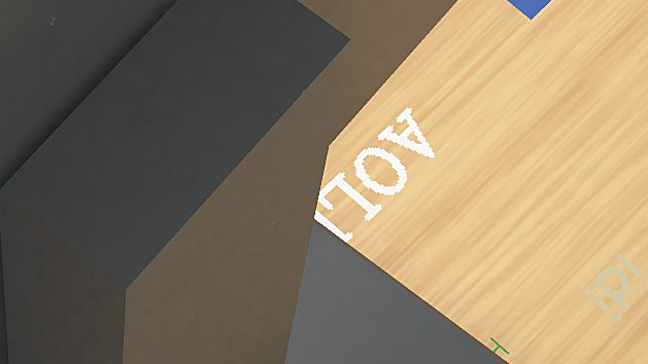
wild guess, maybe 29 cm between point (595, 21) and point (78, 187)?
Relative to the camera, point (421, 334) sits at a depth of 68 cm.
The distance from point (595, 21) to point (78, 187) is 36 cm.
